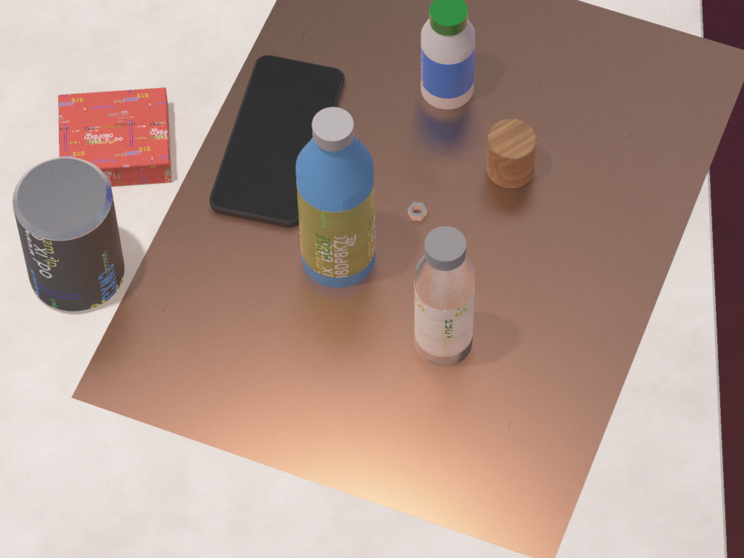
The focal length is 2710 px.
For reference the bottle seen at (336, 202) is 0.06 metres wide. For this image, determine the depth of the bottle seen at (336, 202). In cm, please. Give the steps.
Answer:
True size = 6.0 cm (from the question)
Edges: (298, 199), (373, 195)
Apparent size = sqrt((373 - 298)**2 + (199 - 195)**2) = 75 px
Depth = focal length * true size / apparent size = 2710 * 6.0 / 75 = 216.8 cm
